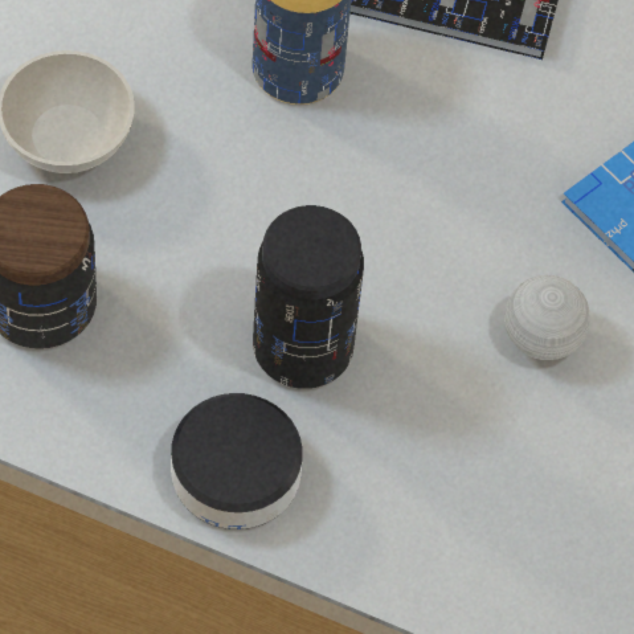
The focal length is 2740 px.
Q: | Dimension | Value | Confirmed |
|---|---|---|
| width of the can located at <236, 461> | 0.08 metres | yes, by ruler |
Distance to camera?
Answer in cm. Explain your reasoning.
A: True size = 8.0 cm (as stated)
Edges: (171, 461), (301, 461)
Size in pixels = 301 - 171 = 130 px
Distance from the camera = focal length * true size / size in pixels = 2740 * 8.0 / 130 = 168.6 cm
